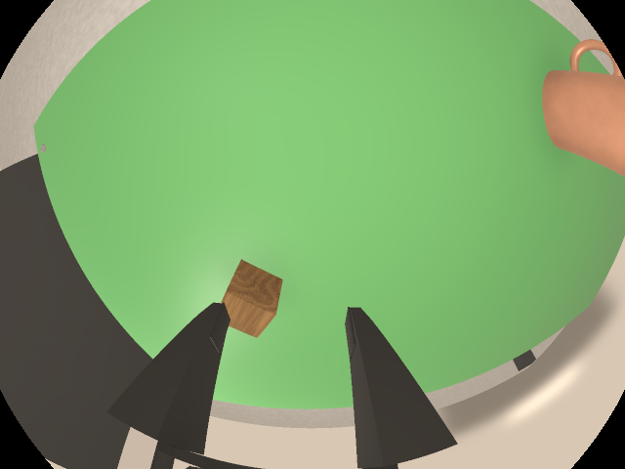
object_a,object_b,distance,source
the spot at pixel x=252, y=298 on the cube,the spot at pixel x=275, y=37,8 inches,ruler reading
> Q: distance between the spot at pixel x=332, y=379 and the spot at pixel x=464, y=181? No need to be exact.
Around 14 inches
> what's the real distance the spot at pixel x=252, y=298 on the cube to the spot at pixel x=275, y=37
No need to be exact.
8 inches
